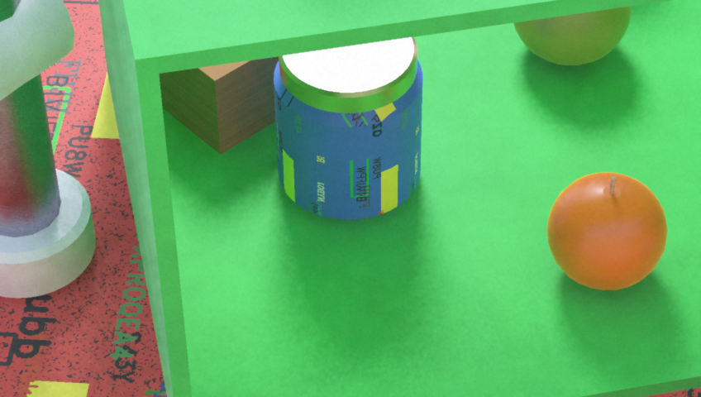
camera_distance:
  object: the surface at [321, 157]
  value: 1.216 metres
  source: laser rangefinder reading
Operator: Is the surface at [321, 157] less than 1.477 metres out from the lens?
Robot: Yes.
